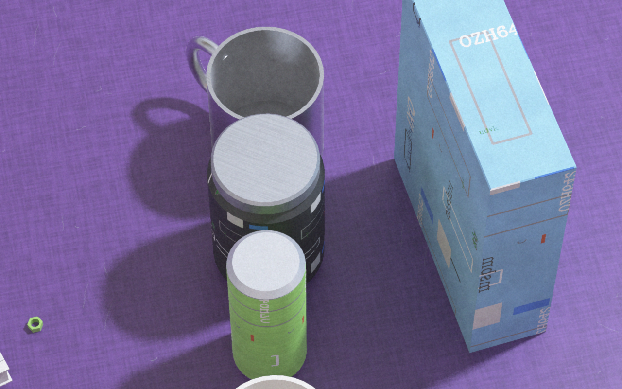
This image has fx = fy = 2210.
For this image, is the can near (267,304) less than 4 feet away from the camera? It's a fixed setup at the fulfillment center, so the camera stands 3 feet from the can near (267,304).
yes
